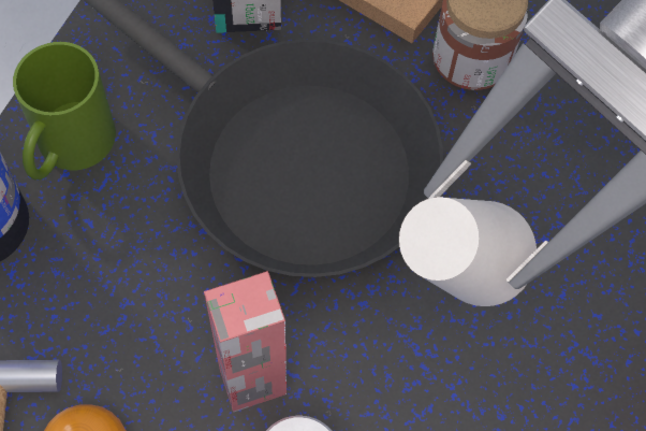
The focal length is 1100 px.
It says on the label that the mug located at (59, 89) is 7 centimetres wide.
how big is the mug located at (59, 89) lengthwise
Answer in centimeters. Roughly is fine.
12
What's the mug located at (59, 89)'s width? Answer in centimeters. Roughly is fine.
7
